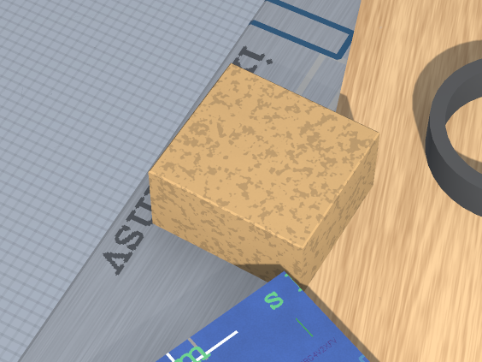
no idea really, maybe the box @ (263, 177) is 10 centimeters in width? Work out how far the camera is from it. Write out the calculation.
True size ≈ 9.9 cm
Edges: (177, 133), (349, 220)
Size in the image = √((349 − 177)² + (220 − 133)²) = 193 px
Focal length ≈ 1550 px
Distance from the camera = focal length × true size / size in the image = 1550 × 9.9 / 193 = 79.5 cm
